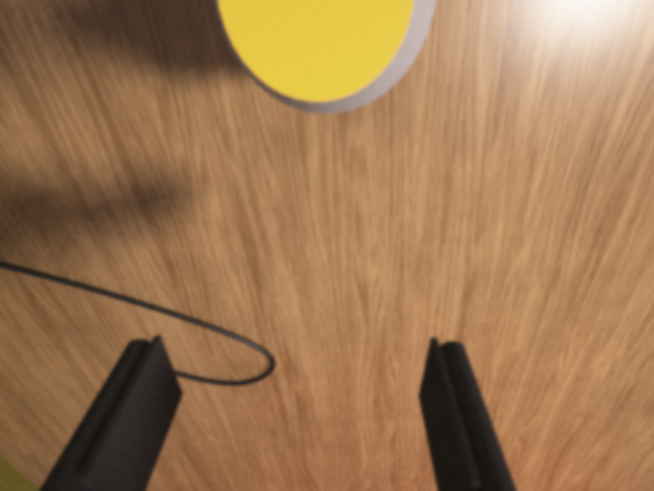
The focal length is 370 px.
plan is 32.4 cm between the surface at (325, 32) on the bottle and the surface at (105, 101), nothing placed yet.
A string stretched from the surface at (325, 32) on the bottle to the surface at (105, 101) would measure 20.9 cm.
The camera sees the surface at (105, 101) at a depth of 21.9 cm.
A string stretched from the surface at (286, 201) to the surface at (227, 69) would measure 8.4 cm.
